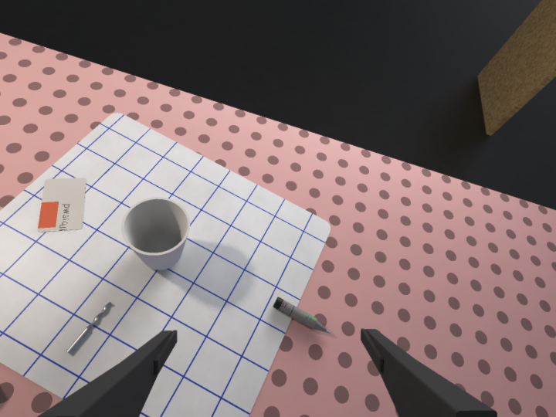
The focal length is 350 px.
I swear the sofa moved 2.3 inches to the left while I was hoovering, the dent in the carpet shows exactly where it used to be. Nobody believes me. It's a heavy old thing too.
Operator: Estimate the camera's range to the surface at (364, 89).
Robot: about 82.5 inches
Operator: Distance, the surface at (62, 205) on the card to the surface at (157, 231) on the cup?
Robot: about 5.5 inches
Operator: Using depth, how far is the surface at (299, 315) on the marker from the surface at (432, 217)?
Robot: about 12.7 inches
